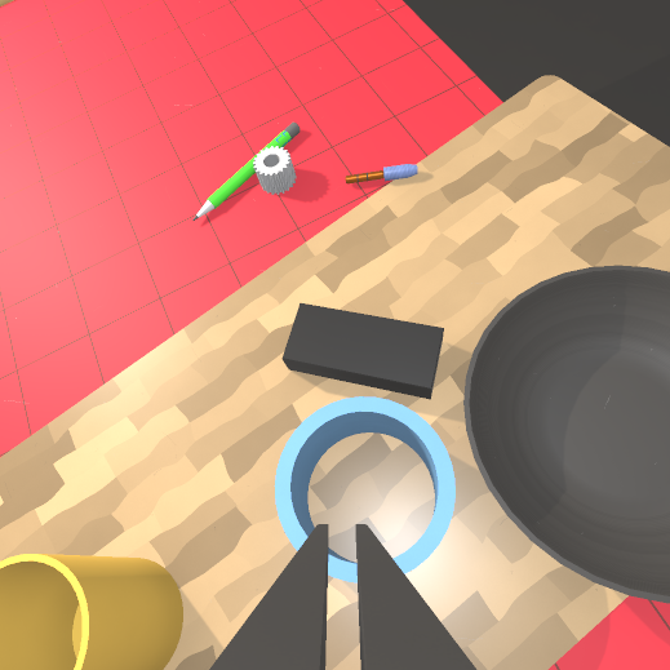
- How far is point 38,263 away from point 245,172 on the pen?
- about 0.187 m
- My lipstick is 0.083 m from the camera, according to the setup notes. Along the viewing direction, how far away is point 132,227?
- about 0.42 m
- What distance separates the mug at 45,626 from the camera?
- about 0.274 m
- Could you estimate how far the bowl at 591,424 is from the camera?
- about 0.302 m
